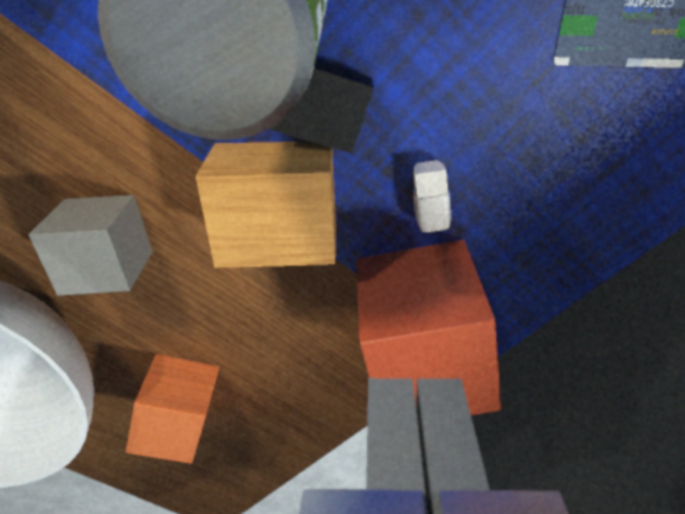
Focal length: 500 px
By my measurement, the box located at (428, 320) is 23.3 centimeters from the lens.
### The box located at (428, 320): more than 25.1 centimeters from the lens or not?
Nope.

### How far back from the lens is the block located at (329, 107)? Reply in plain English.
22.1 centimeters.

